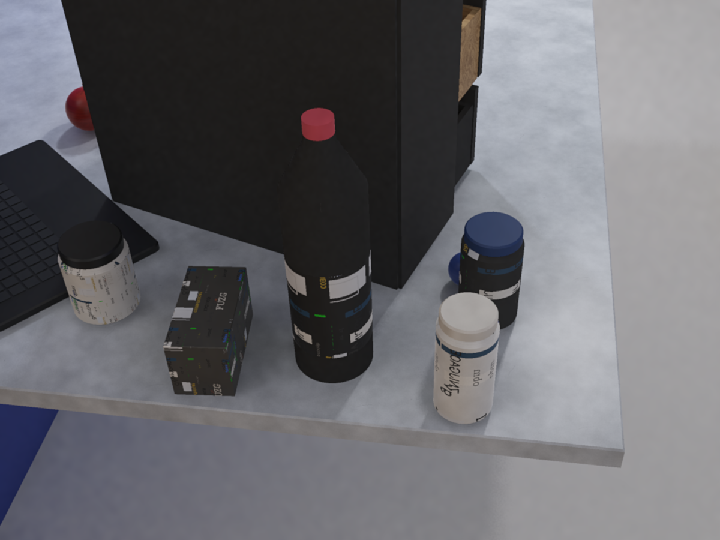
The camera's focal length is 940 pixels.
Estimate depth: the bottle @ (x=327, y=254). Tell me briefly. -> The bottle @ (x=327, y=254) sits 90 cm from the camera.
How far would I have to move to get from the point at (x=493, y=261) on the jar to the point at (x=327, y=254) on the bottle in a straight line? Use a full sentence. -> The straight-line distance between the point at (x=493, y=261) on the jar and the point at (x=327, y=254) on the bottle is 20 cm.
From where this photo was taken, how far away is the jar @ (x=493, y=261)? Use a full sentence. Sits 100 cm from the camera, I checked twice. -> The range from the camera to the jar @ (x=493, y=261) is 100 cm.
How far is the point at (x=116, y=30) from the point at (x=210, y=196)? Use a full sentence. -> The direct distance between the point at (x=116, y=30) and the point at (x=210, y=196) works out to 23 cm.
